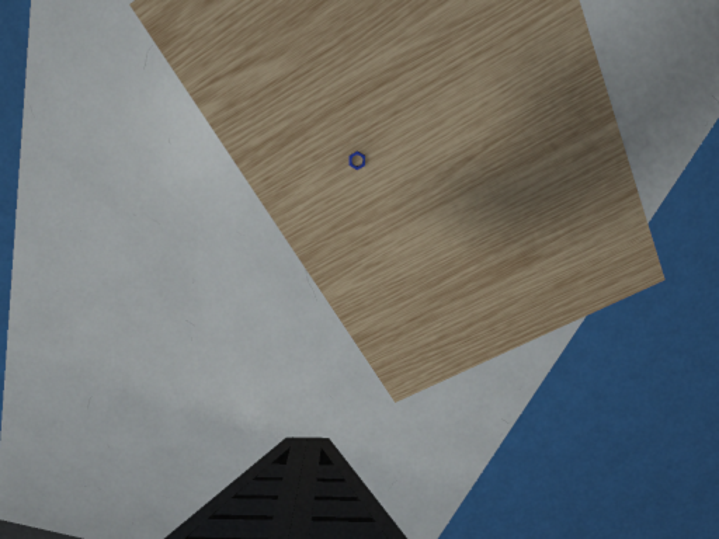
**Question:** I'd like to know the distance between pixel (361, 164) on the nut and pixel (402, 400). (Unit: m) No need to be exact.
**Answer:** Straight line: 0.24 m.

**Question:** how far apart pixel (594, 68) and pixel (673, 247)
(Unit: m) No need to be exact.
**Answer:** The distance is about 1.23 m.

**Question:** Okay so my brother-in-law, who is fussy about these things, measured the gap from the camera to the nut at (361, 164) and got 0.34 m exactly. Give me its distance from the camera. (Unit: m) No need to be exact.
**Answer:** The camera is 0.34 m from the nut at (361, 164).

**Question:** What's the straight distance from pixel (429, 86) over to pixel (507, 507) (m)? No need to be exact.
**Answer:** I get 1.95 m.

